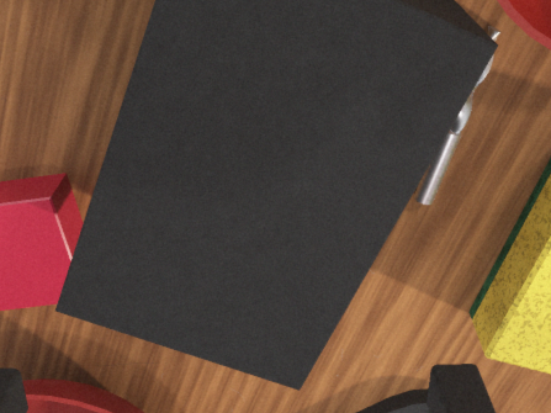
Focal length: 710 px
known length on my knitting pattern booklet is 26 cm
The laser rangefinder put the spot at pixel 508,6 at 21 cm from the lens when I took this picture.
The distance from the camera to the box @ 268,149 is 18.7 cm.
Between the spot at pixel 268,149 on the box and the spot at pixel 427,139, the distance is 4.2 cm.
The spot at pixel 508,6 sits 21 cm from the camera.
